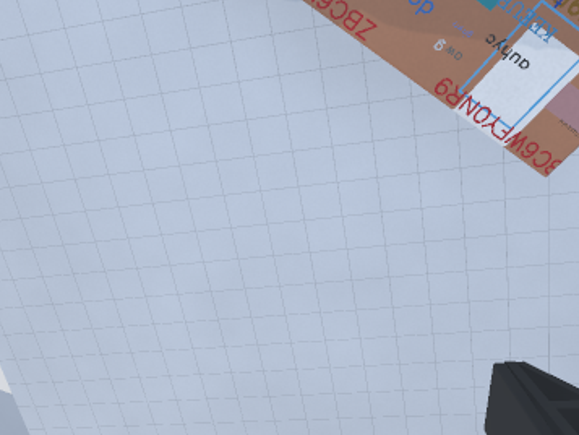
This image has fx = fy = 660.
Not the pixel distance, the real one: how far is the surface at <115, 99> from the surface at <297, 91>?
Around 5.7 cm.

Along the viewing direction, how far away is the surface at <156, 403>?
I'd say 26.4 cm.

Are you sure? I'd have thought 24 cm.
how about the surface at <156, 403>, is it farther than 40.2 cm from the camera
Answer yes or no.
no

